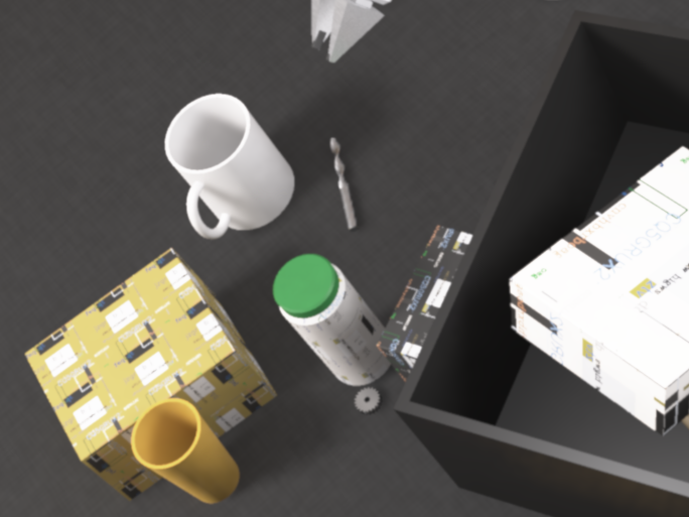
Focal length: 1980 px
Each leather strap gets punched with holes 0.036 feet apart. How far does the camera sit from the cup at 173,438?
About 6 feet.
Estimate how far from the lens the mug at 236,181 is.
It's roughly 6.3 feet from the lens.
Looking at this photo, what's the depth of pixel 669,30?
5.6 feet.
